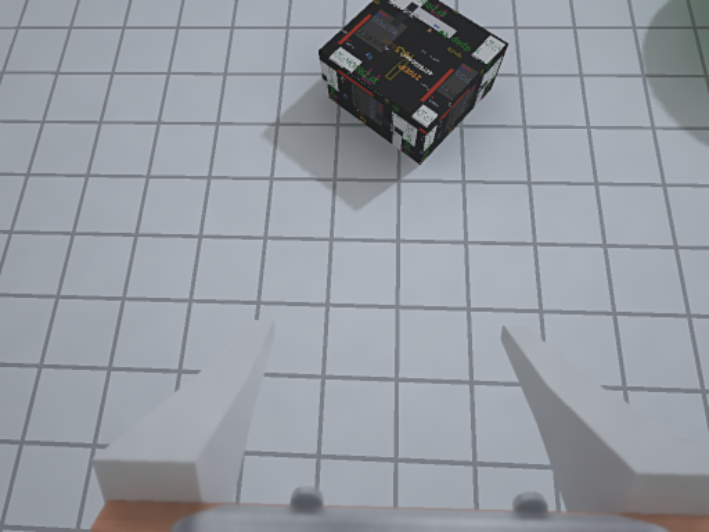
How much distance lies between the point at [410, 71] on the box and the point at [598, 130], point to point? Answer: 14.4 centimeters
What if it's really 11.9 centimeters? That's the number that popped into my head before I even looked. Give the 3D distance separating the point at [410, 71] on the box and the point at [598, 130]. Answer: 14.4 centimeters
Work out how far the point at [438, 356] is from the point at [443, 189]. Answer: 11.3 centimeters
